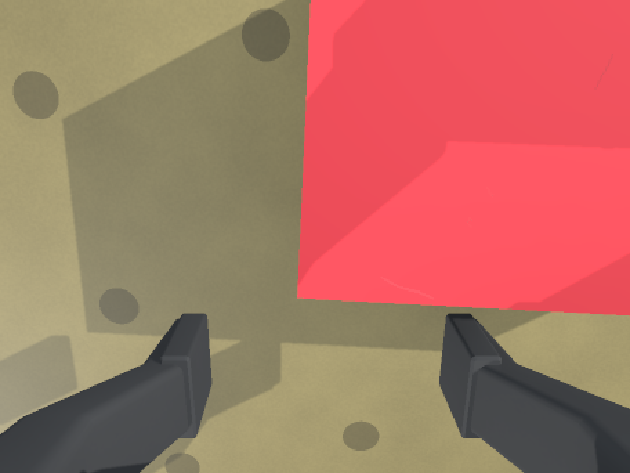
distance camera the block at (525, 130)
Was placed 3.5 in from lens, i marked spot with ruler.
3.5 in.

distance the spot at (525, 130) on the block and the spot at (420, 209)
0.8 in.

